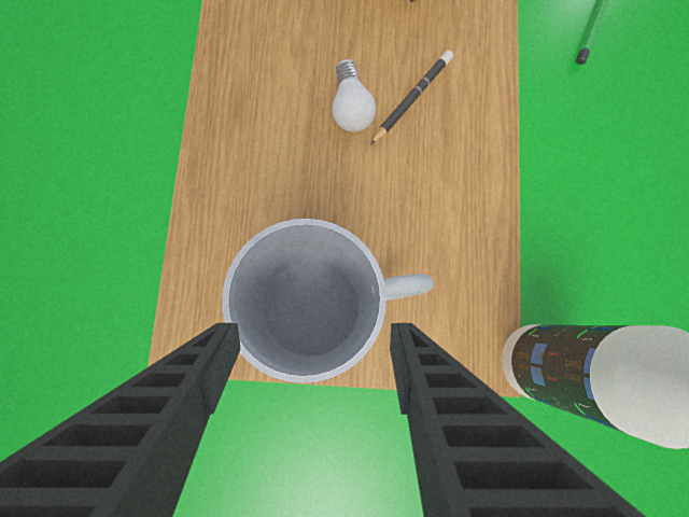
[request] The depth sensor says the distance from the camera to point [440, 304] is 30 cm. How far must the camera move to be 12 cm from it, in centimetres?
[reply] It works out to 18 cm.
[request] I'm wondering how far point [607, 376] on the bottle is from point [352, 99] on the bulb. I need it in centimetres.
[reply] The distance from point [352, 99] on the bulb to point [607, 376] on the bottle is 23.6 cm.
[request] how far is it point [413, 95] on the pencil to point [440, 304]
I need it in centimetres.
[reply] The Euclidean distance from point [413, 95] on the pencil to point [440, 304] measures 17.3 cm.
